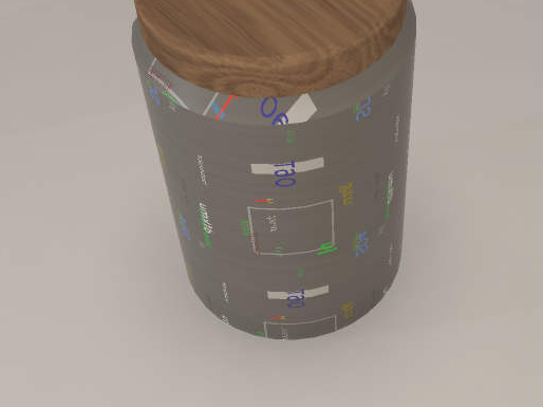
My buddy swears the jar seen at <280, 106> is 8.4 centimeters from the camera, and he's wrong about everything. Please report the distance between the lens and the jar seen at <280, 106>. 24.9 centimeters
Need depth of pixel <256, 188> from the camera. 27.2 centimeters
